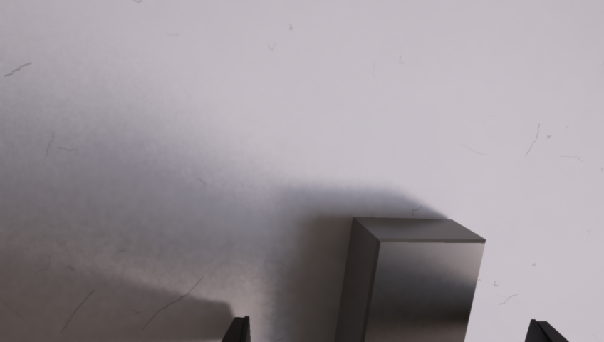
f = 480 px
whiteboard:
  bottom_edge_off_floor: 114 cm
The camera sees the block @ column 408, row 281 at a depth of 12 cm.
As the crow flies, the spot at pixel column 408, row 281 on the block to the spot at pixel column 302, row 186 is 3 cm.
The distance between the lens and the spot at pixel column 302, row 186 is 12 cm.
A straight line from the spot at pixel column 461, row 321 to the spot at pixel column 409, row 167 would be 4 cm long.
